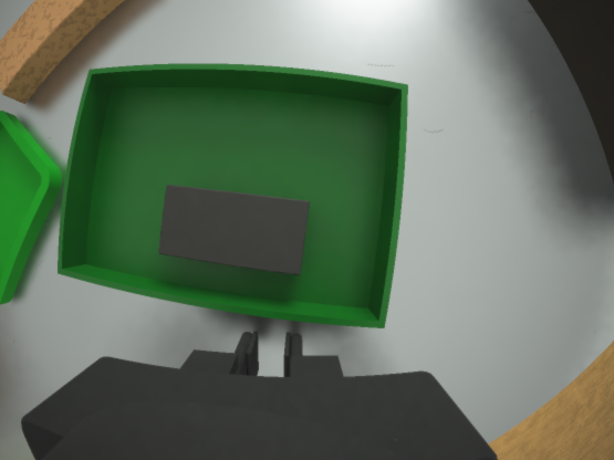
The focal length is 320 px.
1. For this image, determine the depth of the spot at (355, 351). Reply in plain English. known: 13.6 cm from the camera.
The depth is 13.6 cm.
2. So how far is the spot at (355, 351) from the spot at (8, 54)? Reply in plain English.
25.5 cm
